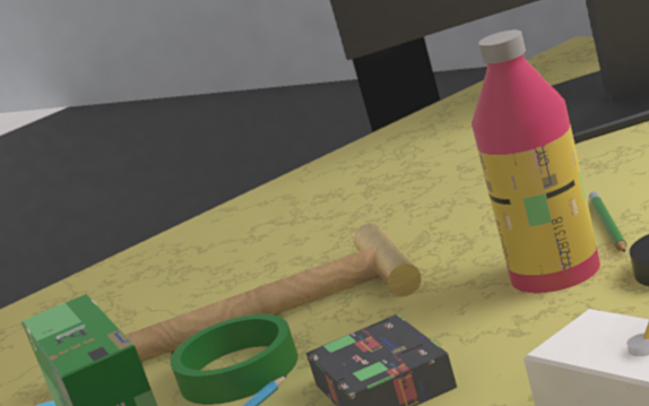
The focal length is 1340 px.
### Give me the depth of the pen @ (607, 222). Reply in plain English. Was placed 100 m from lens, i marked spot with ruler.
That 100 m doesn't fit this picture. I'd estimate 102.9 cm.

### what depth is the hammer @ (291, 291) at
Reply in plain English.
Looks like 105.2 cm.

